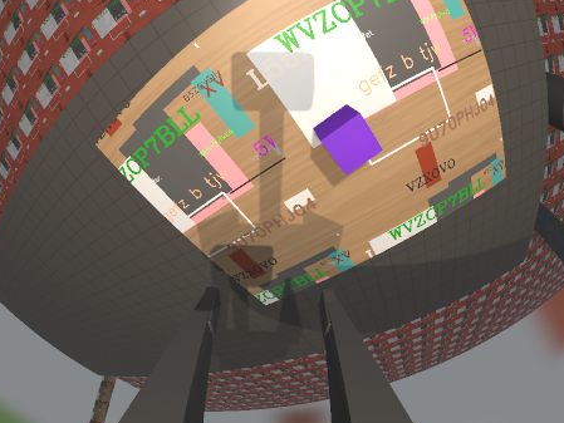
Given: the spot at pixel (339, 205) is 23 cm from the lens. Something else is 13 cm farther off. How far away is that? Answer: 36 cm
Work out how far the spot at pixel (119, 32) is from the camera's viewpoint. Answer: Approx. 62 cm
